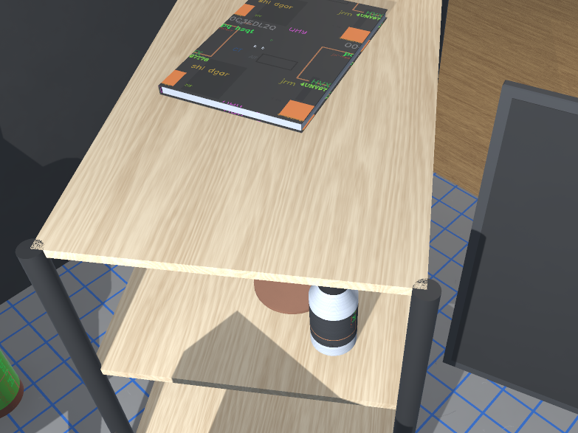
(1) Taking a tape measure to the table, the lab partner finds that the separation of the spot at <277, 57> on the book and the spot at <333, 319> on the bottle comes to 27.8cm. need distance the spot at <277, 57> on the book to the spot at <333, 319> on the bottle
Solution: I get 27.8cm.
